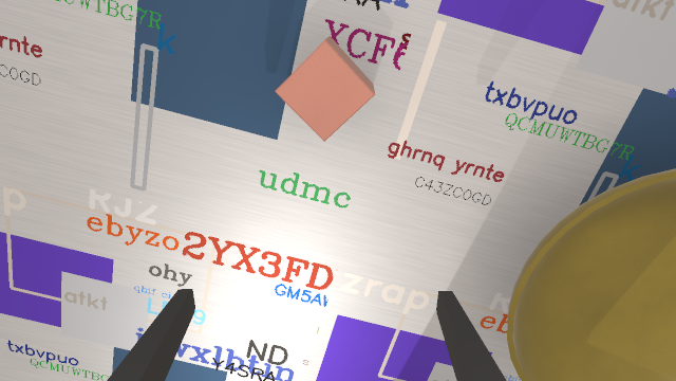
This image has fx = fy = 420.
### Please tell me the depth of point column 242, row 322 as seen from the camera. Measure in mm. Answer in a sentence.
It's 272mm away.

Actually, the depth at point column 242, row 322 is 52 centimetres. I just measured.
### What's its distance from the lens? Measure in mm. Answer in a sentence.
It's 520mm, as stated.

